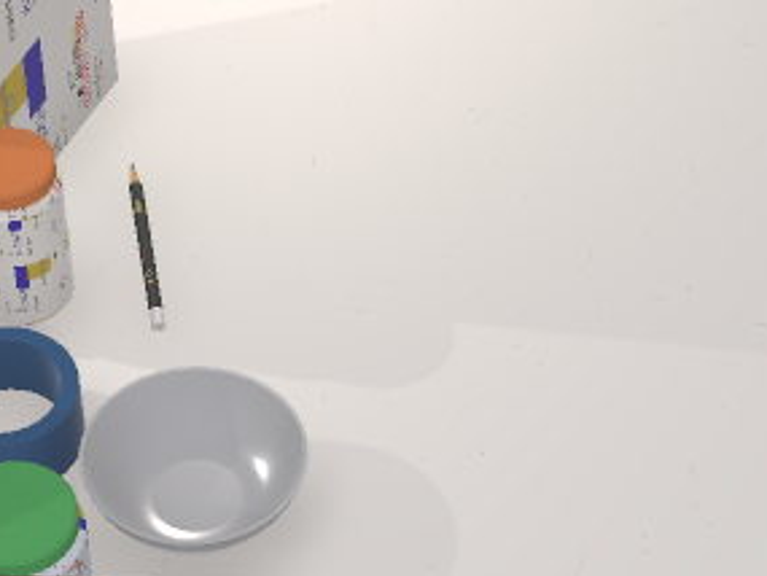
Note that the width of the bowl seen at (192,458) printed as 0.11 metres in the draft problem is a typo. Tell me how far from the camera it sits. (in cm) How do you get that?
Real size: about 13.1 cm
Opposite edges: (121, 529), (266, 385)
Apparent size = sqrt((266 - 121)^2 + (529 - 385)^2) = 204 px
Focal length: about 3510 px
Distance = focal length * real size / apparent size = 3510 * 13.1 / 204 = 225.4 cm
